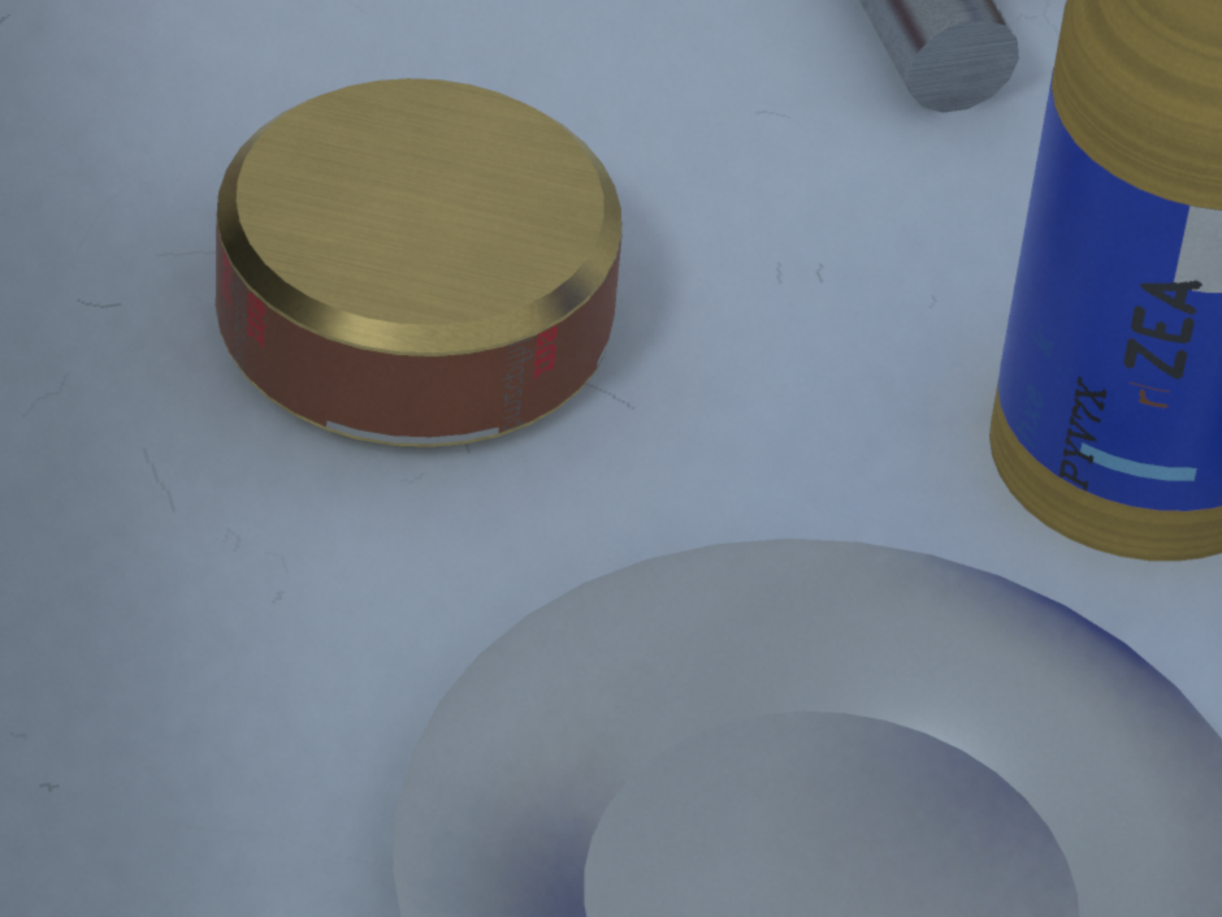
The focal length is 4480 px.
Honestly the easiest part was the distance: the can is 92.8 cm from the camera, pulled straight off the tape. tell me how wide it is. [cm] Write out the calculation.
Depth = 92.8 cm (given)
Endpoints: (216, 262), (619, 262)
Size in pixels = 619 - 216 = 403 px
Physical size = depth × size in pixels / focal length = 92.8 × 403 / 4480 = 8.3 cm
